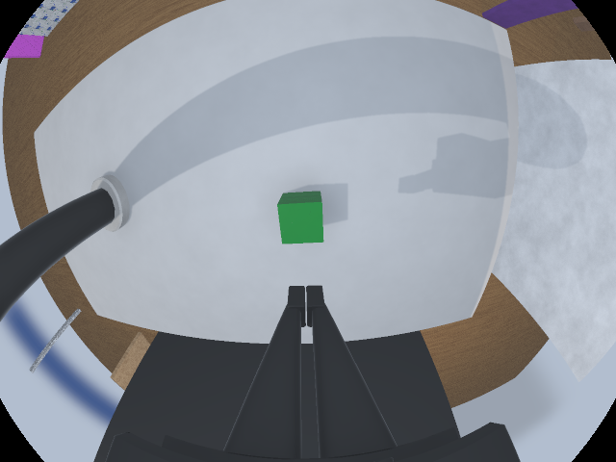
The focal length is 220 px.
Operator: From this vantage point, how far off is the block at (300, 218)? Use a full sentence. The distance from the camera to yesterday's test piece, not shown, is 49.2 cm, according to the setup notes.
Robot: In camera coordinates, the block at (300, 218) has a depth of 21.1 cm.
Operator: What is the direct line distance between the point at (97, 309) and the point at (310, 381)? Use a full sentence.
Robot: Measured point to point, the point at (97, 309) and the point at (310, 381) are 63.8 cm apart.
